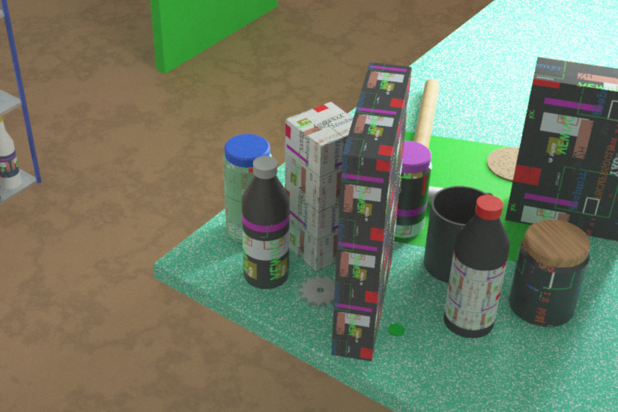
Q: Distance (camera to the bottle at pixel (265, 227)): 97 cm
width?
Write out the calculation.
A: Distance from the camera = 97.0 cm (as stated)
Edge pixels: (242, 222), (289, 222)
Size in the image = 289 − 242 = 47 px
Focal length ≈ 960 px
Actual size = distance from the camera × size in the image ÷ focal length = 97.0 × 47 ÷ 960 = 4.7 cm
